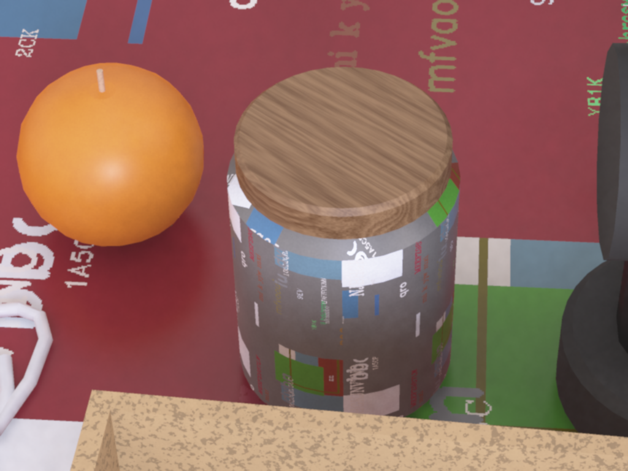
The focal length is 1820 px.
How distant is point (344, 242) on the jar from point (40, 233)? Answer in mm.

199 mm

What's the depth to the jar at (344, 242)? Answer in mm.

622 mm

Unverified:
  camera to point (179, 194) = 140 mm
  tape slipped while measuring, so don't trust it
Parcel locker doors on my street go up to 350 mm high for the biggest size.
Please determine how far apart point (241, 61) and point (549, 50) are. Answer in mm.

144 mm

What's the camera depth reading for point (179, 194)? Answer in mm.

738 mm

